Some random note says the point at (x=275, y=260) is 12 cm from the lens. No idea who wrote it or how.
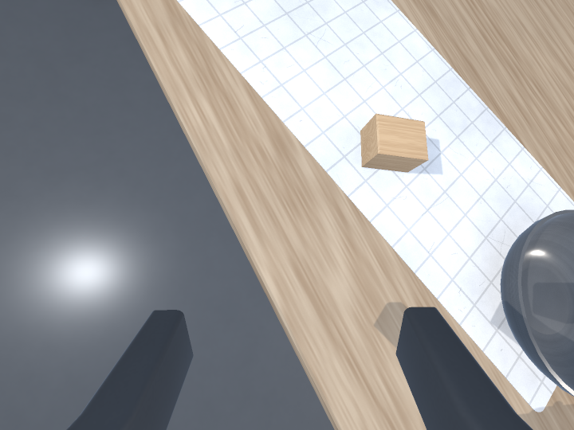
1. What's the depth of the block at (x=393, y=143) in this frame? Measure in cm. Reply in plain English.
It's about 23 cm away.
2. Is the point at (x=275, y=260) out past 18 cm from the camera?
yes
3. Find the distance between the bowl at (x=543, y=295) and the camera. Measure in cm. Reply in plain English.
Close to 26 cm.
